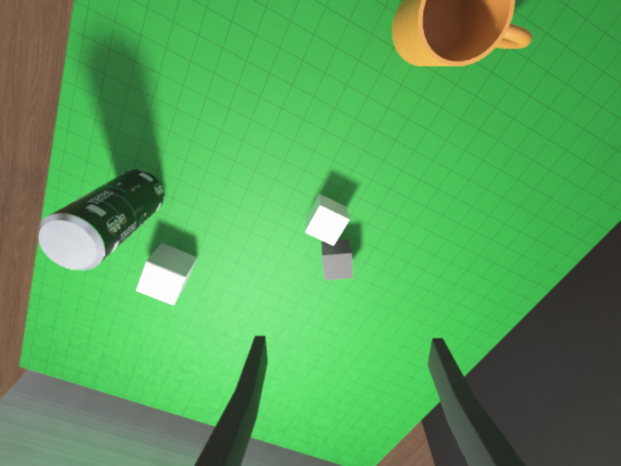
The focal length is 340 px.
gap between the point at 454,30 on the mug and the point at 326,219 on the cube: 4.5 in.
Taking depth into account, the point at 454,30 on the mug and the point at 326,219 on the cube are 4.5 in apart.
